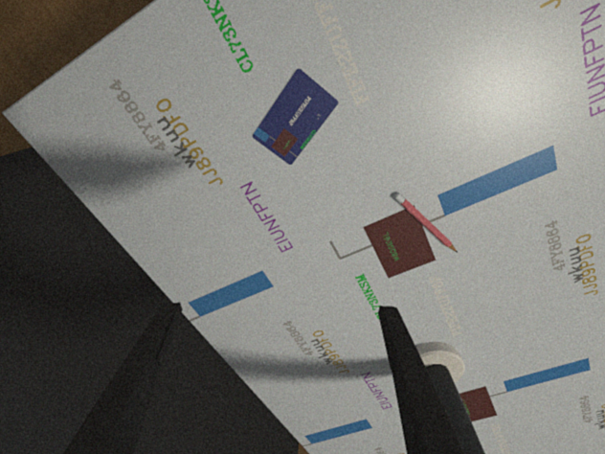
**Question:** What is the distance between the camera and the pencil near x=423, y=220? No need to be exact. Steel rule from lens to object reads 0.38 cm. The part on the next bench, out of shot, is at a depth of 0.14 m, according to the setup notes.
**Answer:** Roughly 0.38 m. The 0.38 cm figure must have the wrong number or unit.

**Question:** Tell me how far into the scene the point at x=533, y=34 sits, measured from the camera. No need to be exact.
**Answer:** 0.3 m

